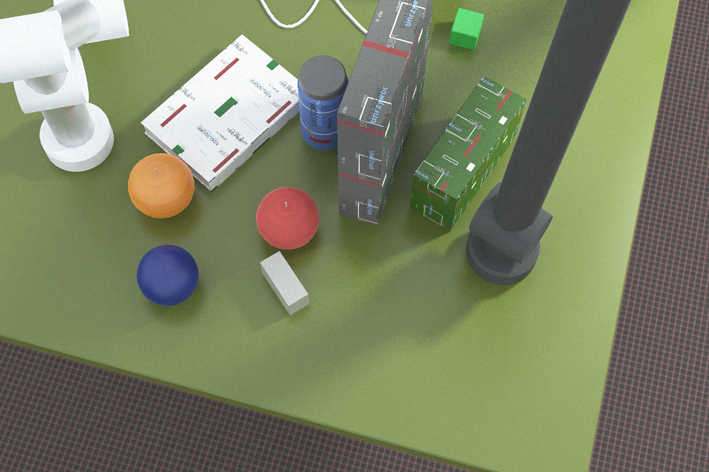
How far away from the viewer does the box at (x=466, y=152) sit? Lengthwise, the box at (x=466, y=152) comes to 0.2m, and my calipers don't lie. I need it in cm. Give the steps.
Real size = 20.0 cm (from the question)
Endpoints: (423, 214), (508, 90)
Apparent size = sqrt((508 - 423)^2 + (214 - 90)^2) = 150 px
Focal length ≈ 1130 px
Depth = focal length * real size / apparent size = 1130 * 20.0 / 150 = 150.7 cm
